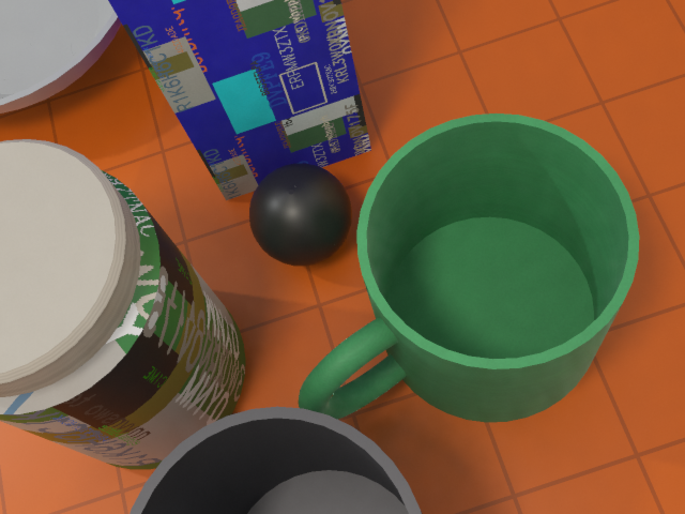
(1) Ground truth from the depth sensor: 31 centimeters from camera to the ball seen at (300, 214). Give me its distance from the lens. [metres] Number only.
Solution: 0.31
